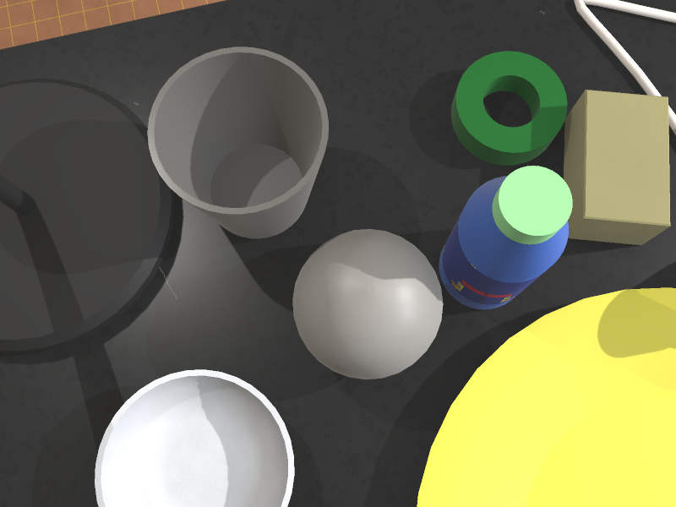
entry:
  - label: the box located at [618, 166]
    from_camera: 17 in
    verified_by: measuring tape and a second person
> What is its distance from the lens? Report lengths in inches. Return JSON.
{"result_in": 17}
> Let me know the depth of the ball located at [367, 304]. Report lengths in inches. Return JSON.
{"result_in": 14.6}
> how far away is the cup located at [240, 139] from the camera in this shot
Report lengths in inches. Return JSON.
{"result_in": 18.4}
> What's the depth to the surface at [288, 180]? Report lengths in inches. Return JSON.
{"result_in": 18.5}
